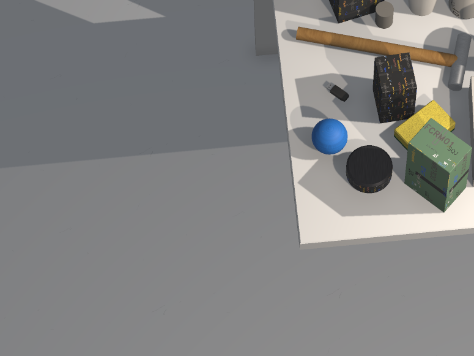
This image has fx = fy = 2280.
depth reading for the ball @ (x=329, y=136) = 4.17 m
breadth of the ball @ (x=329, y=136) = 0.06 m
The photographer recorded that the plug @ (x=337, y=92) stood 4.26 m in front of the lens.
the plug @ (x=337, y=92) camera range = 4.26 m
